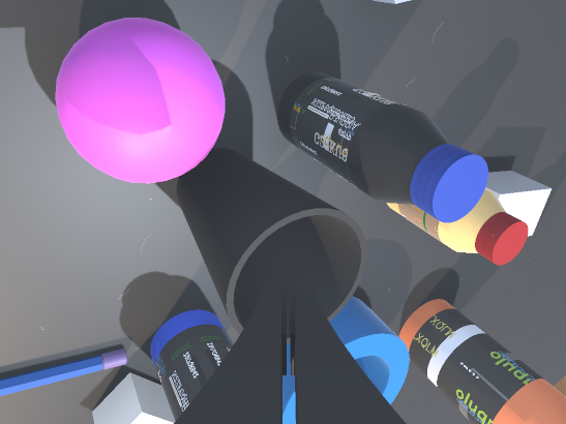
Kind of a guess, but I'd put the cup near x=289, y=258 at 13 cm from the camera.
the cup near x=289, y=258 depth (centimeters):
24
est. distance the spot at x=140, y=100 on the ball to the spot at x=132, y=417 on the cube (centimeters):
19.8
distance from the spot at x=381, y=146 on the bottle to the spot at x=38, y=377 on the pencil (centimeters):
22.3
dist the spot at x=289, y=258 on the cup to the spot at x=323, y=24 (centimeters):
12.9
